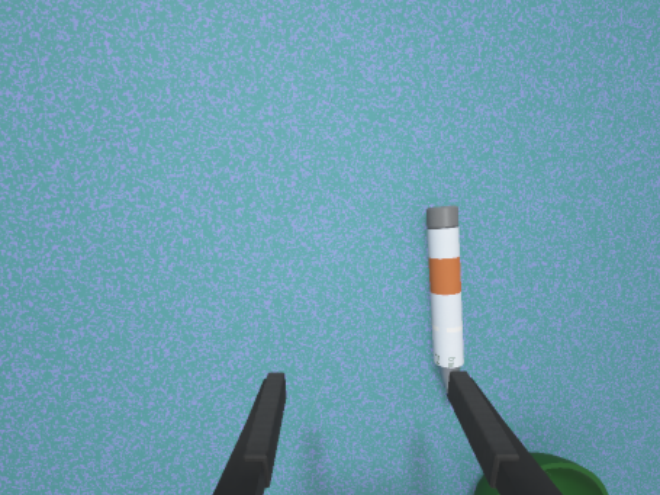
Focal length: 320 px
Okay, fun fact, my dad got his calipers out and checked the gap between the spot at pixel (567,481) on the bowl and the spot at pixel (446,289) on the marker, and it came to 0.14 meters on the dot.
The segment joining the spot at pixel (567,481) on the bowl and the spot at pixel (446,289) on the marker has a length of 0.14 meters.
